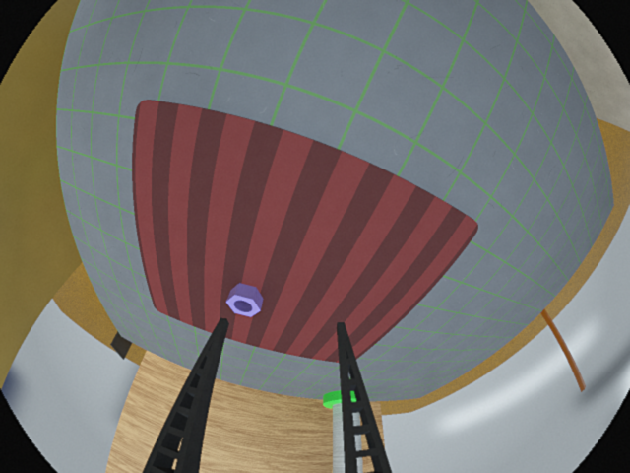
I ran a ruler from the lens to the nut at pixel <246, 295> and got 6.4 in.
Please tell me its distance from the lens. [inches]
The camera is 6.4 in from the nut at pixel <246, 295>.
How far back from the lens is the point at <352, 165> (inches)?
The camera is 4.6 in from the point at <352, 165>.
